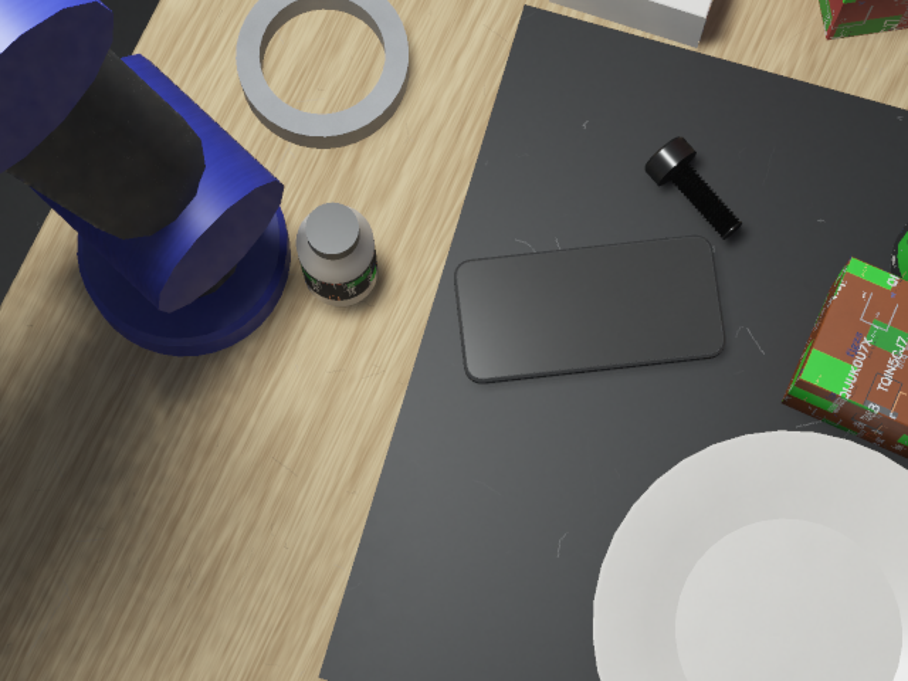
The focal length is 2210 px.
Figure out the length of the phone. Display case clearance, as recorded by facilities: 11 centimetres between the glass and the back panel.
Estimated 16 centimetres.
